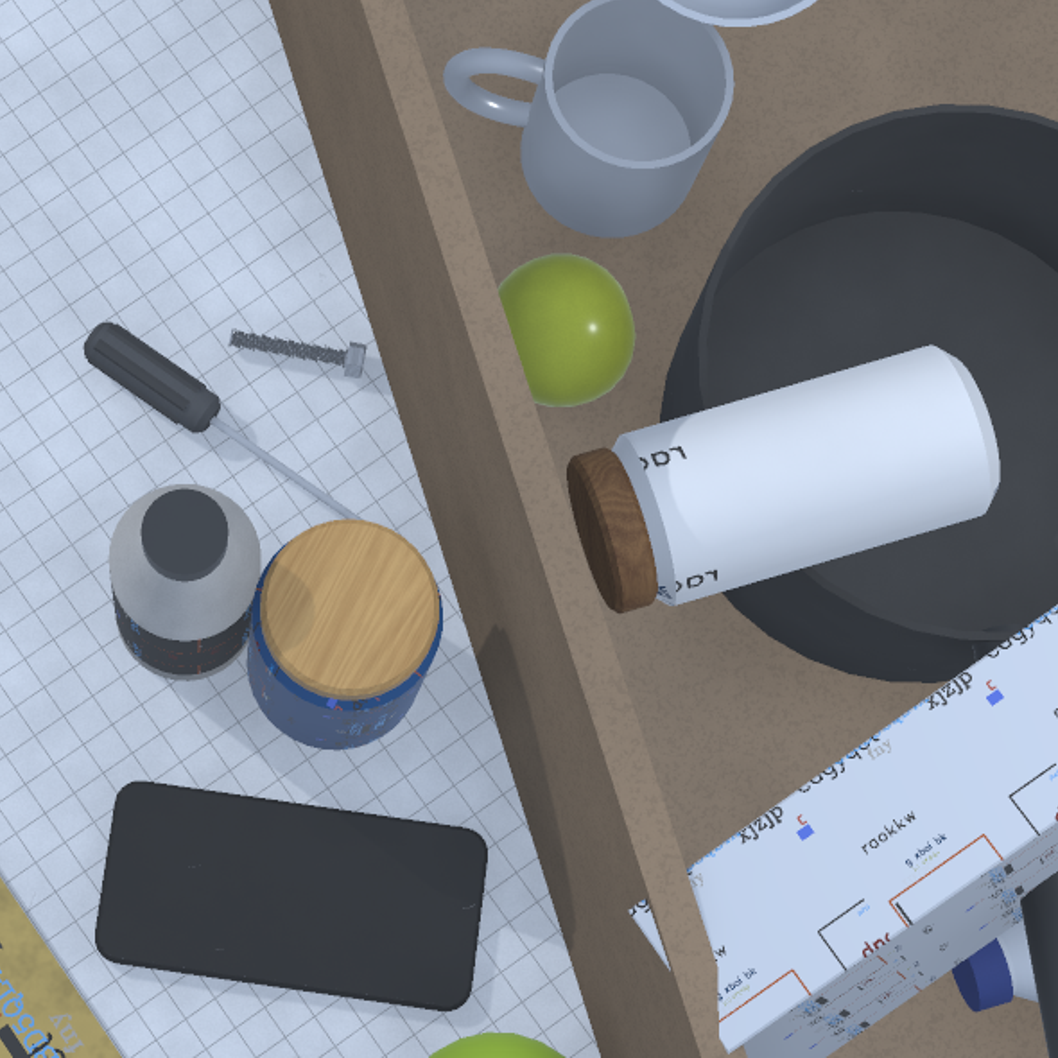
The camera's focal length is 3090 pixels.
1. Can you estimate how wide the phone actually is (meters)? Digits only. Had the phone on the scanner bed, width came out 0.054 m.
0.054
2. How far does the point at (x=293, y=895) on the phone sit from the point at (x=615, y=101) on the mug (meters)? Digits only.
0.272
